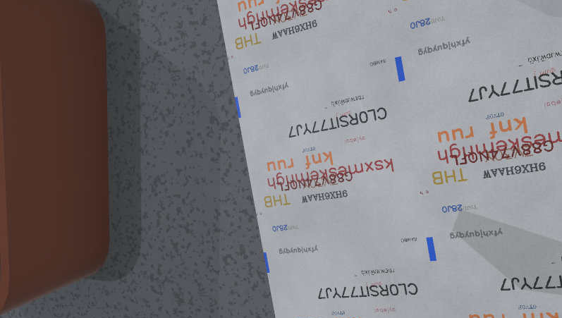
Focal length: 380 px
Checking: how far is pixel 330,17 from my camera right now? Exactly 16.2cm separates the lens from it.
Depth: 16.2cm.
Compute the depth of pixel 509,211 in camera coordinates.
The depth is 14.4cm.
